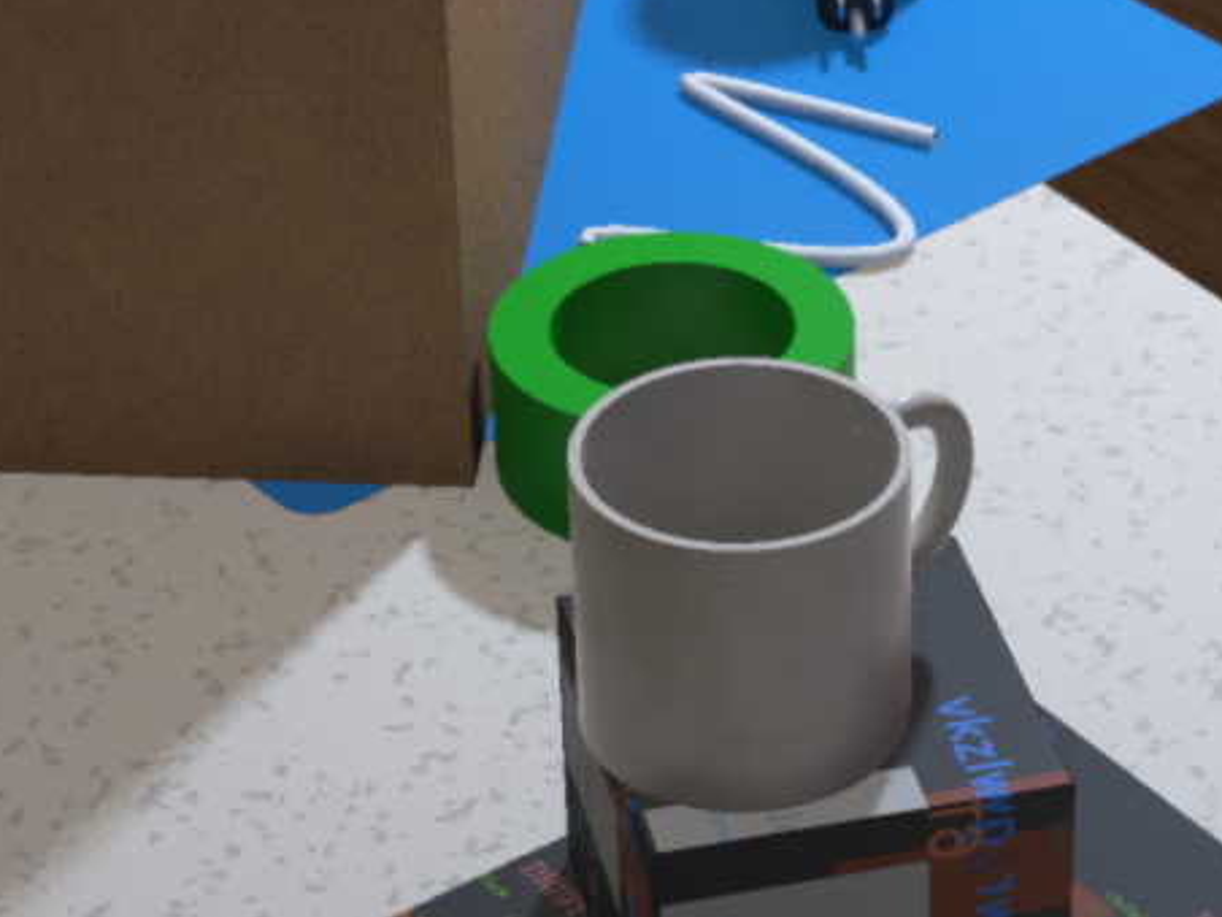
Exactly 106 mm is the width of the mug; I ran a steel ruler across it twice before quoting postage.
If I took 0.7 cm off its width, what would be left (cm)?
9.9 cm
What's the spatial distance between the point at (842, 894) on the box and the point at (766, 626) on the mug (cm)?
10.6 cm
